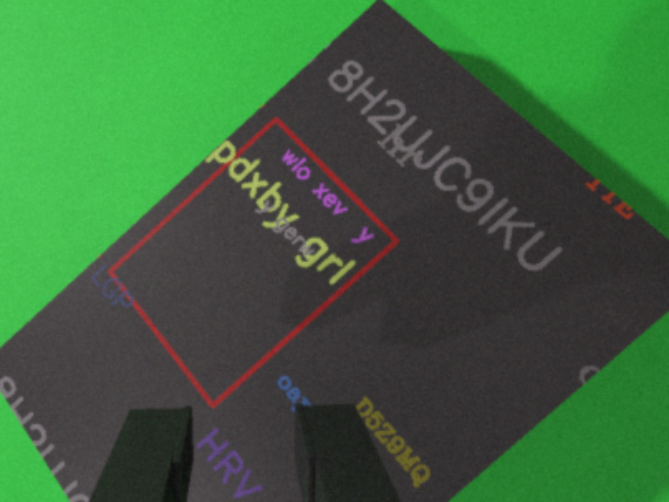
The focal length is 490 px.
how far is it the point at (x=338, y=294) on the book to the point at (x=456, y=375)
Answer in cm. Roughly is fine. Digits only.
4
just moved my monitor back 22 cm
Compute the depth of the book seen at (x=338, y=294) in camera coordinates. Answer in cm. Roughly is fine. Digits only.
15
